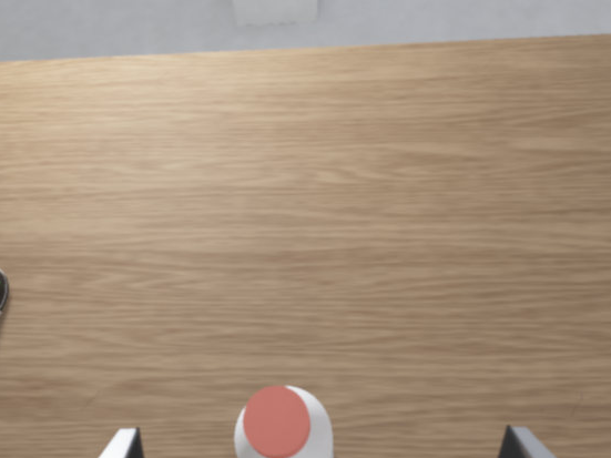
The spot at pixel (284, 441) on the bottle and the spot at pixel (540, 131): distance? 372 mm
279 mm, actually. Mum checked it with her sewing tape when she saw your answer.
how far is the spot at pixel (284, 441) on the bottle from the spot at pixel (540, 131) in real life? 279 mm
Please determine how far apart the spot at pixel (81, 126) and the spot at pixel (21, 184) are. 60 mm
